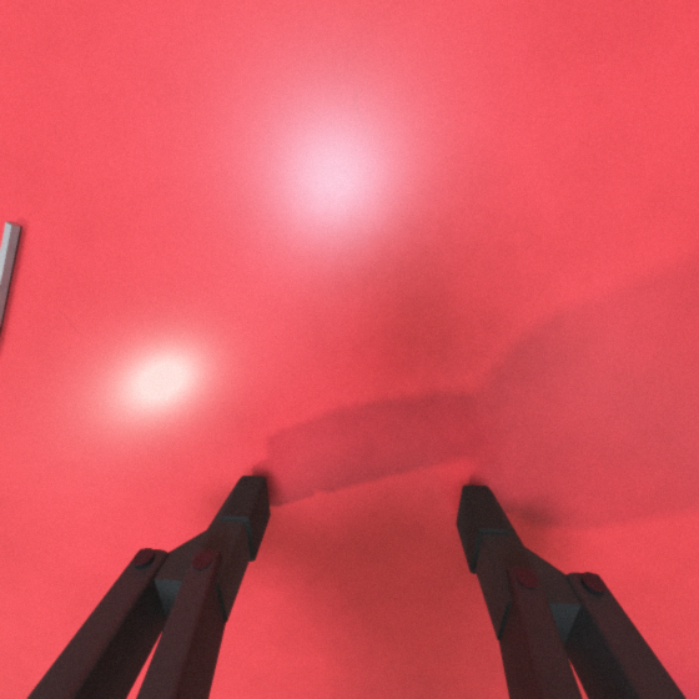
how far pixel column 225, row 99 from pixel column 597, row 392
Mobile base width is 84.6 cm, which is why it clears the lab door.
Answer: 12.9 cm.
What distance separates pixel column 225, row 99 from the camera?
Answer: 7.9 cm.
